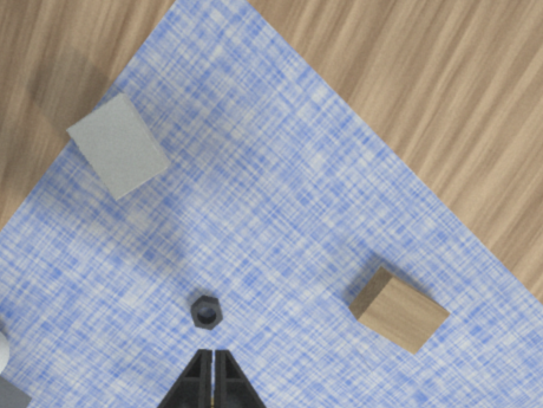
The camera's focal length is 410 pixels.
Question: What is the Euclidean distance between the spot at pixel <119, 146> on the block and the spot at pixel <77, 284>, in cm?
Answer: about 8.4 cm

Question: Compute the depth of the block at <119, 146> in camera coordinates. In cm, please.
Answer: about 18.5 cm

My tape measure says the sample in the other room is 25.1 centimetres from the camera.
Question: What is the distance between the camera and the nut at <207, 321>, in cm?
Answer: about 22.2 cm

